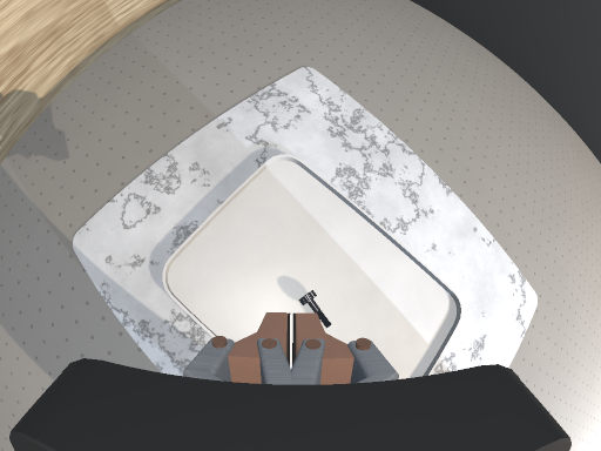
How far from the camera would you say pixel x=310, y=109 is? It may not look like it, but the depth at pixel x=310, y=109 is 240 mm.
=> 240 mm
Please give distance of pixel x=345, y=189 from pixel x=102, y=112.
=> 231 mm
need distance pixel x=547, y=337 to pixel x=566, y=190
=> 214 mm
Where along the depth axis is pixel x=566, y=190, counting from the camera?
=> 284 mm
